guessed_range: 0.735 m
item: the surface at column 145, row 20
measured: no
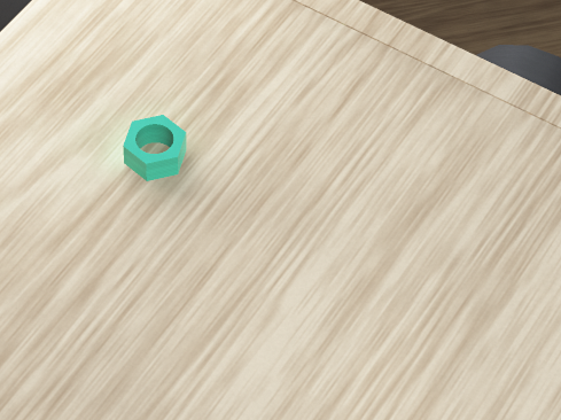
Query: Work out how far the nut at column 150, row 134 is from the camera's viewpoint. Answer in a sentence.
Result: I'd estimate 0.383 m.
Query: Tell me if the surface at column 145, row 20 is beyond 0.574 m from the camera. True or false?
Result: false
